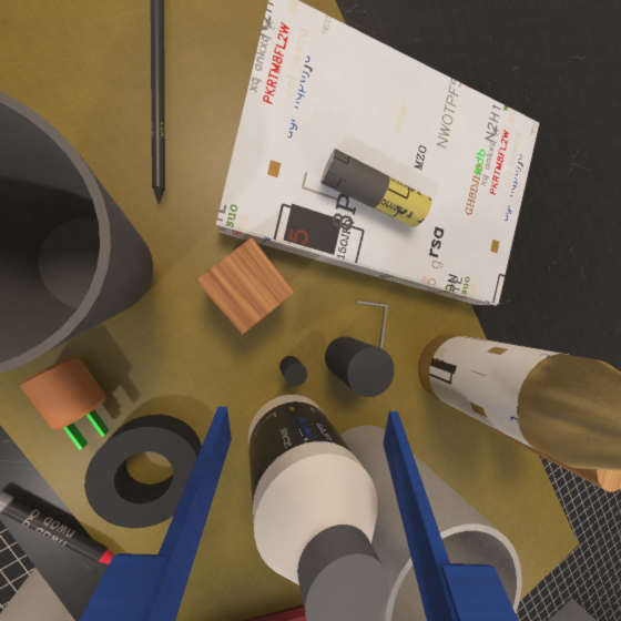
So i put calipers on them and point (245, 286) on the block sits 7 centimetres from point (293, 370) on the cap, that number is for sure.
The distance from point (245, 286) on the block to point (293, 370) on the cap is 7 centimetres.
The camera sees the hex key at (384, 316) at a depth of 24 centimetres.
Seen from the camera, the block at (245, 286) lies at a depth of 16 centimetres.
